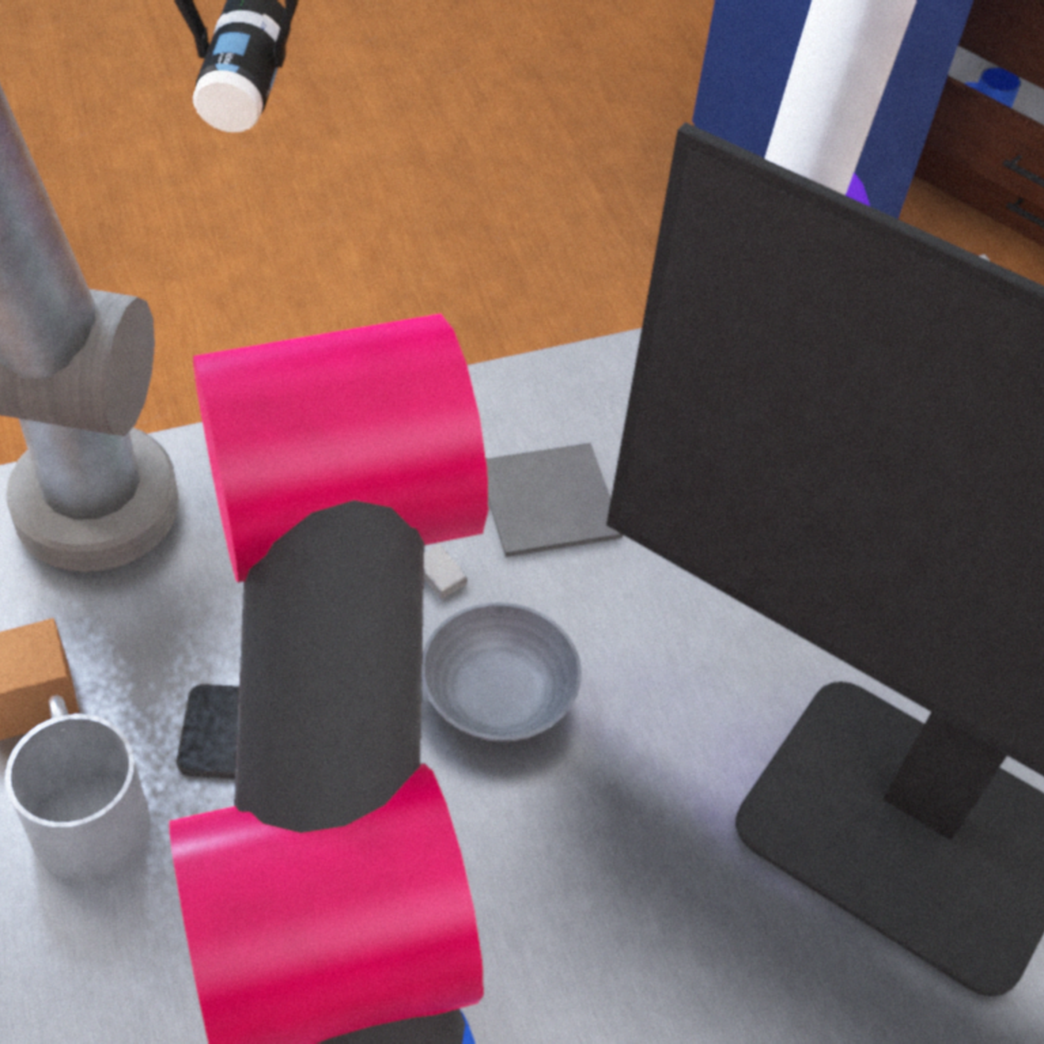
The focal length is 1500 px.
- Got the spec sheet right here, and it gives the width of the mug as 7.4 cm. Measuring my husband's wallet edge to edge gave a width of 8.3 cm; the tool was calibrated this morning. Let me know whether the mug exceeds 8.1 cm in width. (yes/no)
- no
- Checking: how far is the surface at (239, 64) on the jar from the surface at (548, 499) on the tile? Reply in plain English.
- I get 43.4 cm.
